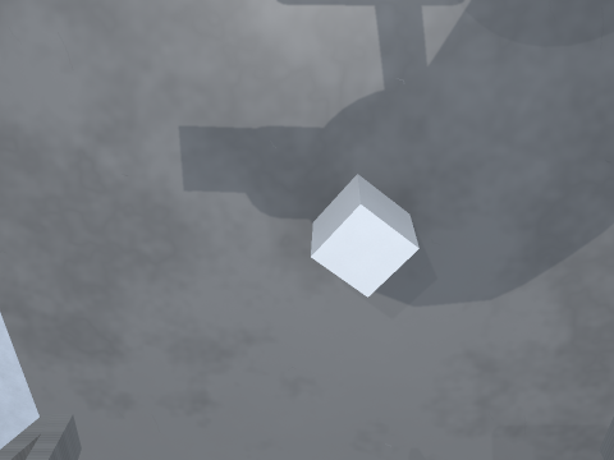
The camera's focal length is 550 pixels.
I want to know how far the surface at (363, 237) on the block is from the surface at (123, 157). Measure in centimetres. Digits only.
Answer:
12.7
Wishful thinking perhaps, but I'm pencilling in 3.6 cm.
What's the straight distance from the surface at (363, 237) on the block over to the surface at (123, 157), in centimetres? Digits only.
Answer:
12.7
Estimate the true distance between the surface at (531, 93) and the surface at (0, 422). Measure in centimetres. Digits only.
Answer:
181.1
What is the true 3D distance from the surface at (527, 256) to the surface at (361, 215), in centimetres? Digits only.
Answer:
10.5
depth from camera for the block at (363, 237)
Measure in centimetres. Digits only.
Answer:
25
